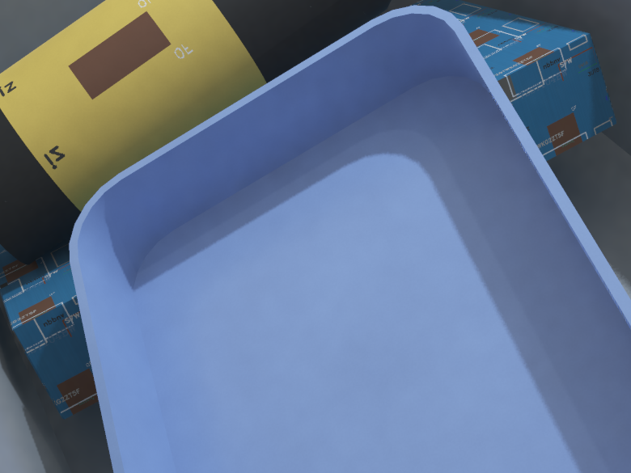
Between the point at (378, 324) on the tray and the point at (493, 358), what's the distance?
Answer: 0.056m.
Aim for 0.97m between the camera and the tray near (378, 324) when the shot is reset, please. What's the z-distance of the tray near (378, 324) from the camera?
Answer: 0.508m.
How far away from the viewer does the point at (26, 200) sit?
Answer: 0.601m.
